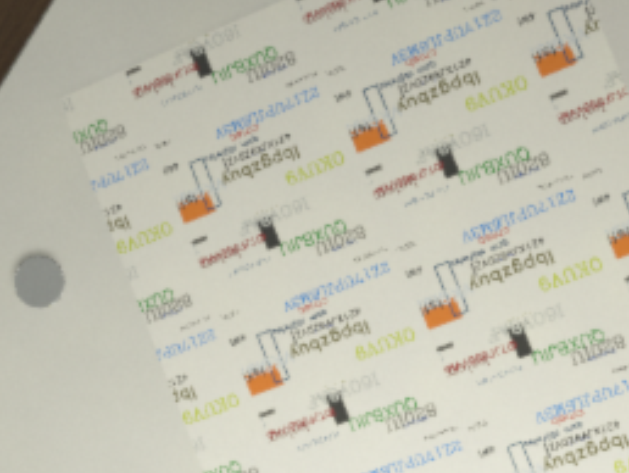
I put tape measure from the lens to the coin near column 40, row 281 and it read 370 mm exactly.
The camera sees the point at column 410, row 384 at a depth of 364 mm.
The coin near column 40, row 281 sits 370 mm from the camera.
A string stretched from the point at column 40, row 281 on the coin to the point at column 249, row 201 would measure 95 mm.
